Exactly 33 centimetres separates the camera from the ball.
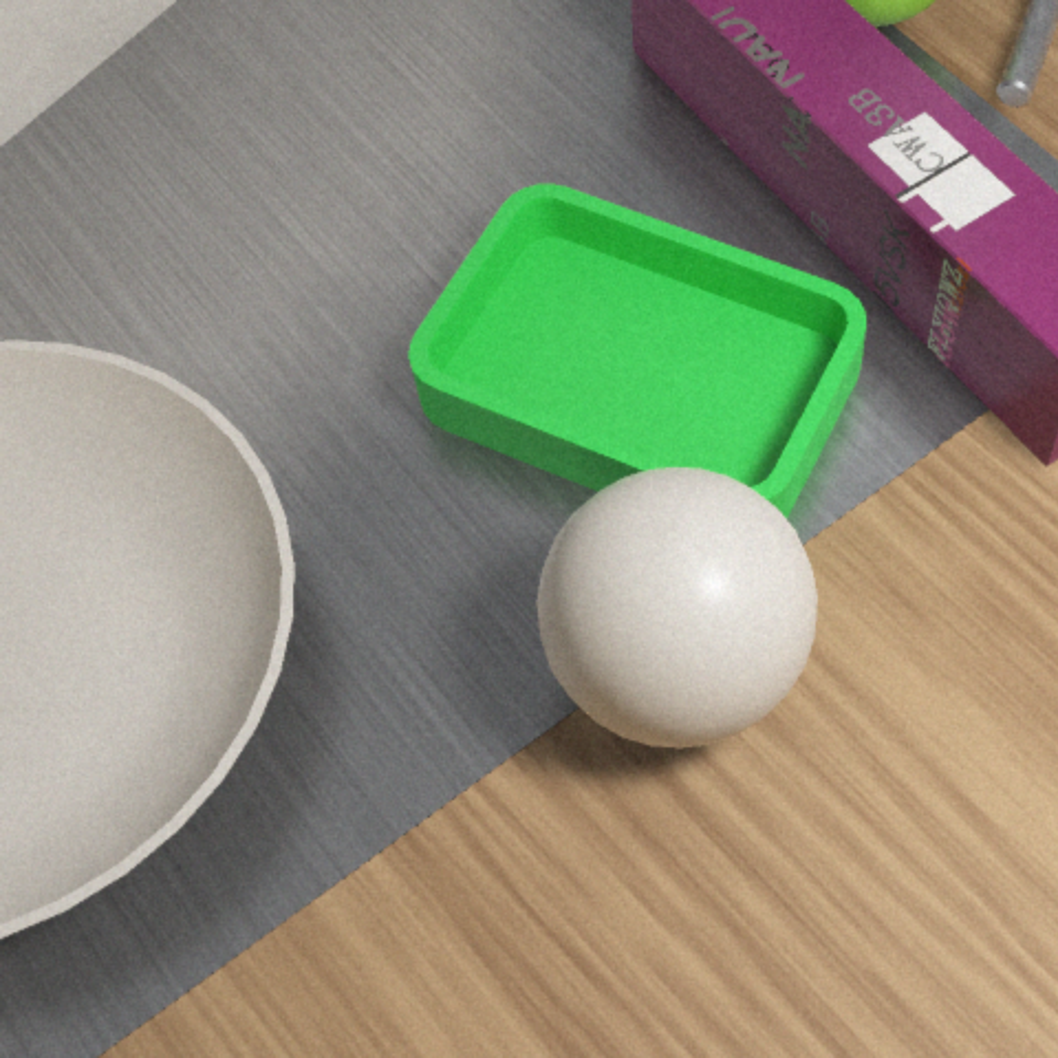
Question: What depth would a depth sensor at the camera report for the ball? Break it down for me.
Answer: Distance = 33.0 cm (given)
So the depth is 33.0 cm.
